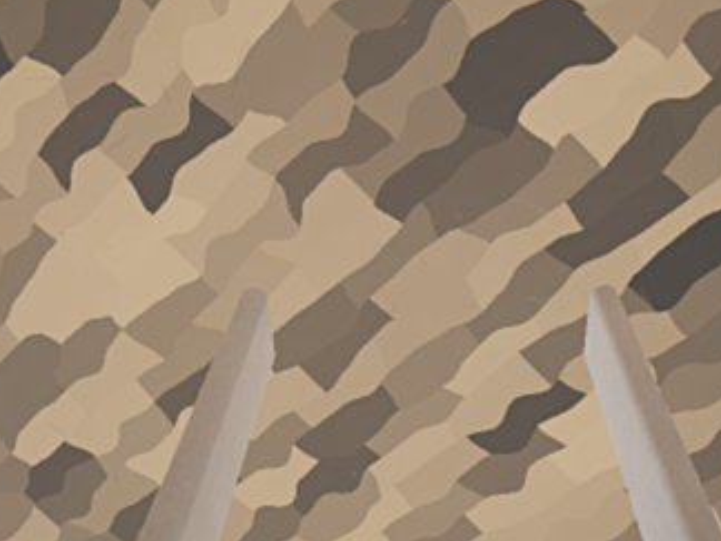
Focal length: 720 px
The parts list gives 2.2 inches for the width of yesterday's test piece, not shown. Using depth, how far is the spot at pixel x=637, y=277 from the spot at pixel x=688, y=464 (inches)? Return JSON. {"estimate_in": 3.5}
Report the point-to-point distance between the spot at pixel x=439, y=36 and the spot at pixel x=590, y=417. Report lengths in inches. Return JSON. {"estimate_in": 3.8}
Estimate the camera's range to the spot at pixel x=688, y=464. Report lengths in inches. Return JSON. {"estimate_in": 2.8}
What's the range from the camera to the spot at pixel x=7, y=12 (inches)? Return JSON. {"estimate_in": 6.3}
